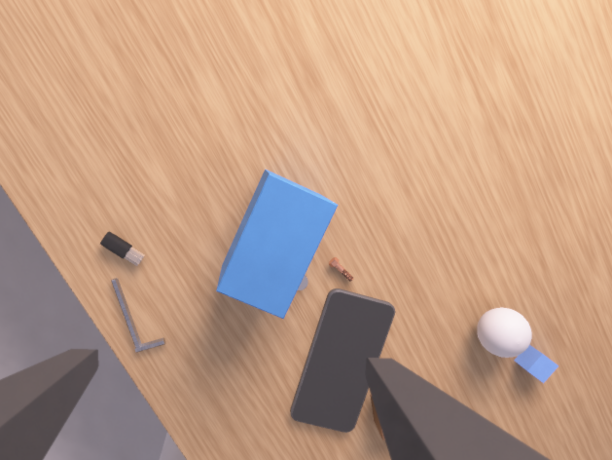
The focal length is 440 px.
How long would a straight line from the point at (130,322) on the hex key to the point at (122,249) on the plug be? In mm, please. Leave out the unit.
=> 77
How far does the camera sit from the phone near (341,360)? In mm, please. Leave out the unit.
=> 460
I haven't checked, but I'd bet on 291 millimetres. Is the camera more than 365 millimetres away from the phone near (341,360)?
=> Yes
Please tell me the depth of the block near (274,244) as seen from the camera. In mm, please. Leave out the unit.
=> 350
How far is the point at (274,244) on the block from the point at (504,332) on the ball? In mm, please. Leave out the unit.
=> 249
